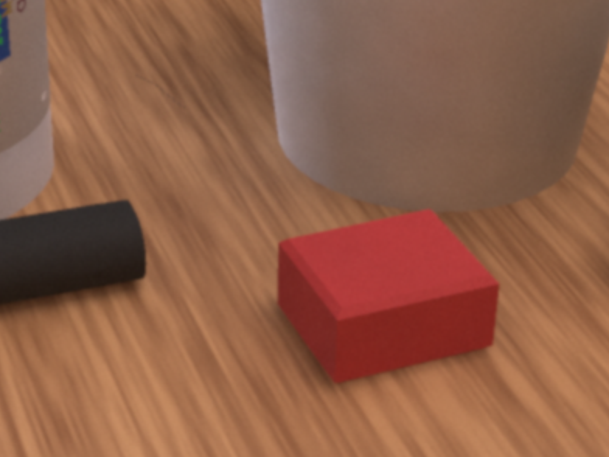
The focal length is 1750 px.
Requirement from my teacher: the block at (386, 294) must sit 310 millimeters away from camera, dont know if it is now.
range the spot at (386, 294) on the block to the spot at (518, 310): 36 millimeters
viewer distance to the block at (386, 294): 299 millimeters
